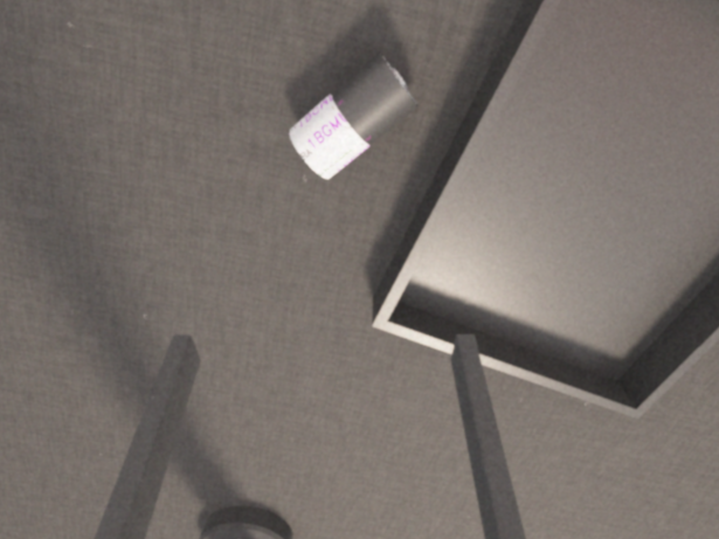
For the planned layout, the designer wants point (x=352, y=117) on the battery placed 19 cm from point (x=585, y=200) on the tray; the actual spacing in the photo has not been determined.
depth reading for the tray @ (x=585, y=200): 27 cm
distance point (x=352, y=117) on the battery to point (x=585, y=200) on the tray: 15 cm
